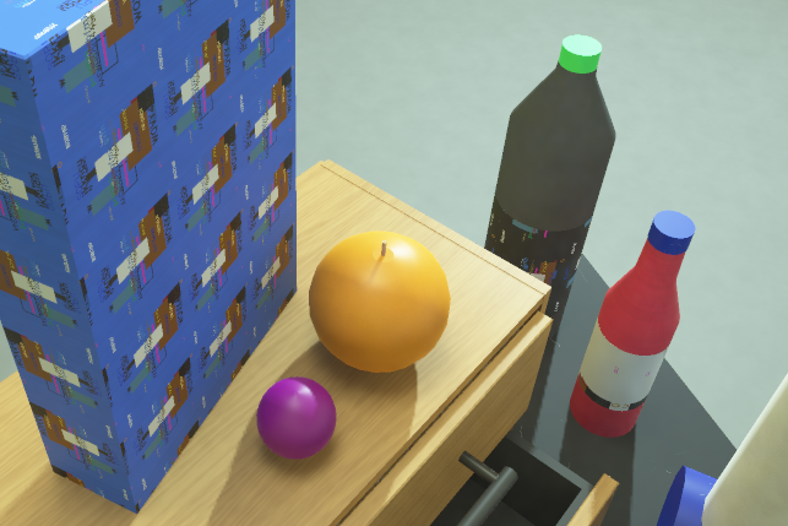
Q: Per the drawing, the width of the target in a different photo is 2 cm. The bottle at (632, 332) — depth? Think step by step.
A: Physical span ~ 5.7 cm
Edge pixels: (601, 310), (673, 335)
Span in pixels = sqrt((673 - 601)**2 + (335 - 310)**2) = 76 px
Focal length ~ 870 px
Depth = focal length * physical span / span in pixels = 870 * 5.7 / 76 = 65.2 cm
